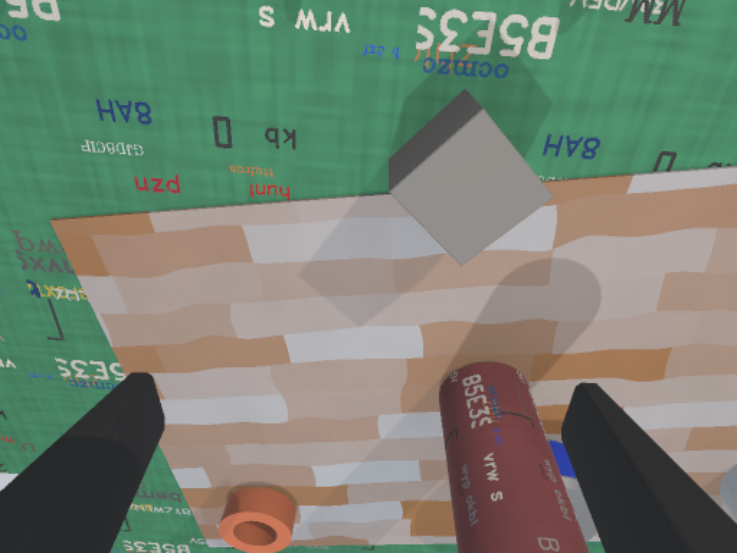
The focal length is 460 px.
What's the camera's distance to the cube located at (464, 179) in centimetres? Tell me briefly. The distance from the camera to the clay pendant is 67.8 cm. Roughly 16.7 cm.
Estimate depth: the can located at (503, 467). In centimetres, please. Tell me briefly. Looks like 20.2 cm.
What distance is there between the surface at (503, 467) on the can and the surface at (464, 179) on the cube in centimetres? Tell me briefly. ~12.7 cm
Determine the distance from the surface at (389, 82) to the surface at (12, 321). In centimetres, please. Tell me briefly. I get 25.3 cm.
